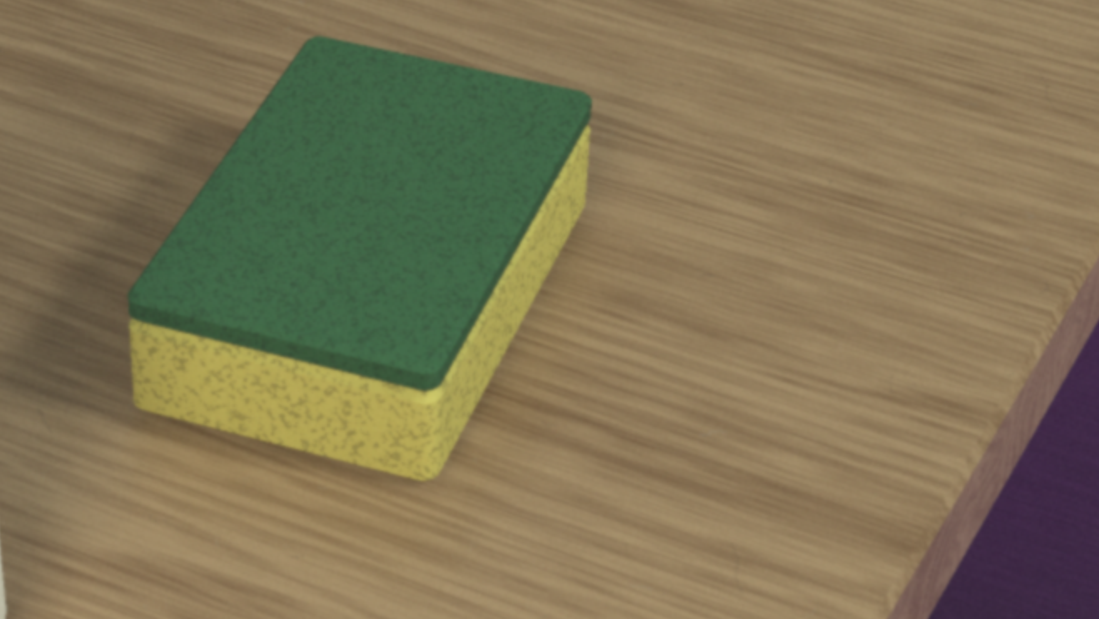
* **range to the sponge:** 55.8 centimeters
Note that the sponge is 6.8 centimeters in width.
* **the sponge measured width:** 6.8 centimeters
